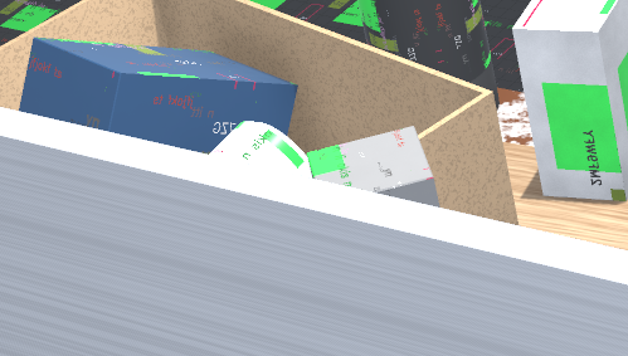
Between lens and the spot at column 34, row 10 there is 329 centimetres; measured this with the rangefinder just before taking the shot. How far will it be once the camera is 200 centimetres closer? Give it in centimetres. 129 centimetres.
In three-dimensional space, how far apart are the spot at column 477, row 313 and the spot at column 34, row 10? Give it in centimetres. 251.3 centimetres.
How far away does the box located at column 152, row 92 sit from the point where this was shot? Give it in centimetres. 140.1 centimetres.
